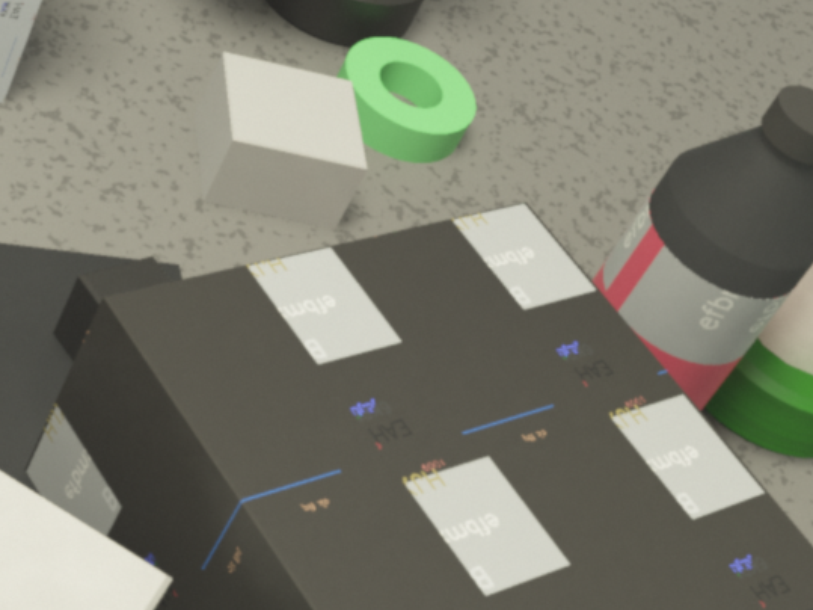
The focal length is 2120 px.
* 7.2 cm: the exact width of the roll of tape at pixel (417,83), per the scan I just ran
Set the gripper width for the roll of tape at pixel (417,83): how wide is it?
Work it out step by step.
Real size ≈ 7.2 cm (your figure)
Answer: 7.2 cm
